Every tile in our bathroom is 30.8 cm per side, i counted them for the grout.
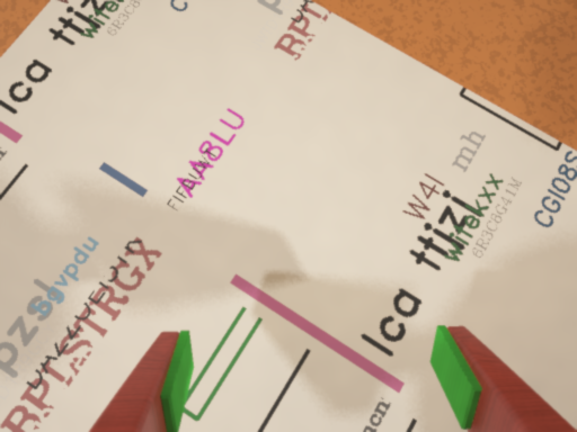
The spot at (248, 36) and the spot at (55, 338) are 14.1 cm apart.
